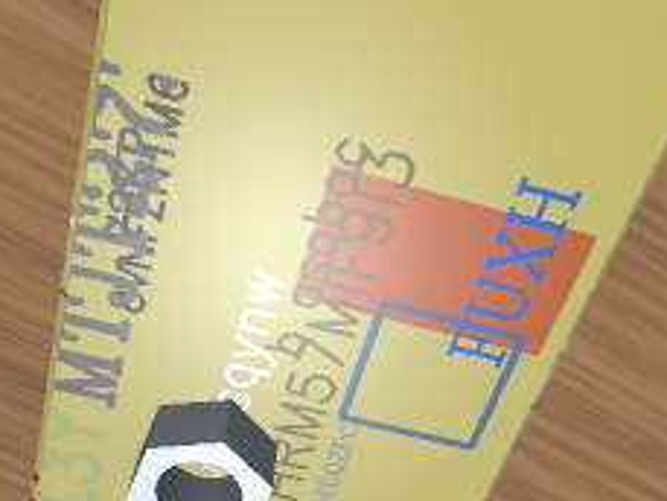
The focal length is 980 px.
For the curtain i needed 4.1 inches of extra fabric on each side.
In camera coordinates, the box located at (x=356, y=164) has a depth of 3.3 inches.
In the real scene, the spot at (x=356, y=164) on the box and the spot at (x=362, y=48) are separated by 0.4 inches, point to point.
